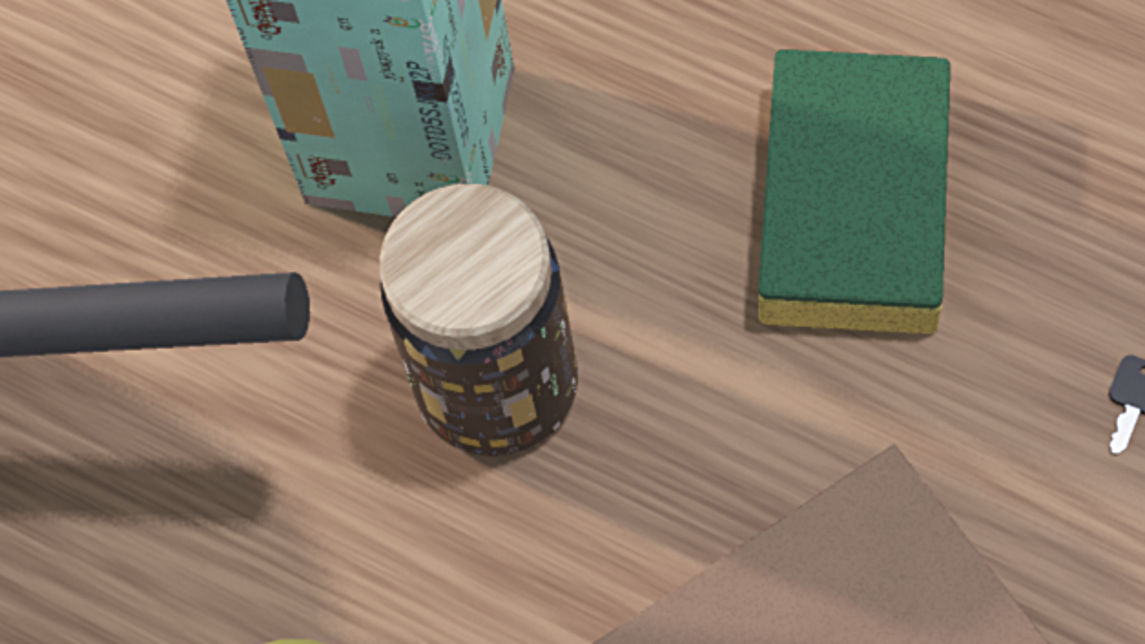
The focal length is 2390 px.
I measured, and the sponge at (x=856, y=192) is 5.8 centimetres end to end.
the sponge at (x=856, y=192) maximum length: 5.8 centimetres
